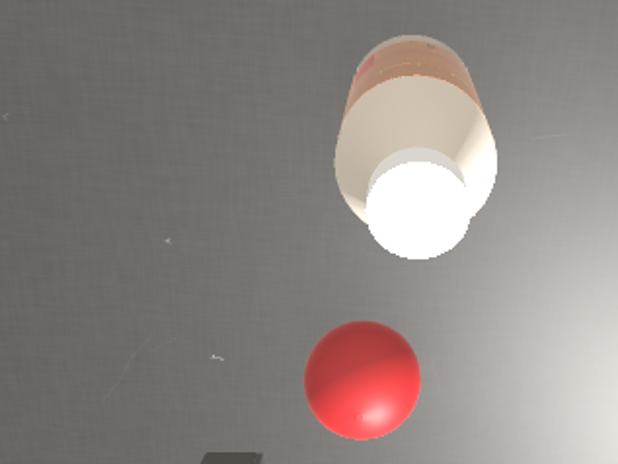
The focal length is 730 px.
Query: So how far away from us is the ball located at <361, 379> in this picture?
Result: 32.5 cm
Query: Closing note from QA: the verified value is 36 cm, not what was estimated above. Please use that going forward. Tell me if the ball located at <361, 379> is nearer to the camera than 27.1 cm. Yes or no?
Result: no
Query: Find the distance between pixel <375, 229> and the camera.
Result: 23.2 cm
